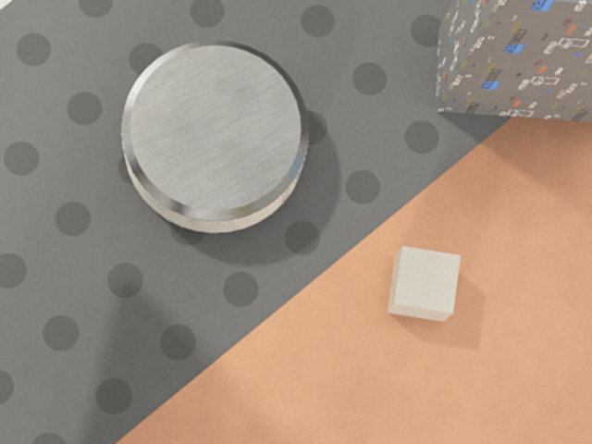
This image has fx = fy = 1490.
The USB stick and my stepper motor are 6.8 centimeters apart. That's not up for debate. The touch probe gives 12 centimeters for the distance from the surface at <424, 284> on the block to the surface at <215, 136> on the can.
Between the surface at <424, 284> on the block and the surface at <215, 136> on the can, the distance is 12 centimeters.
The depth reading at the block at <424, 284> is 69.7 centimeters.
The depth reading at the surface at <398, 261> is 70.8 centimeters.
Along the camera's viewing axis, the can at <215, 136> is 69.6 centimeters out.
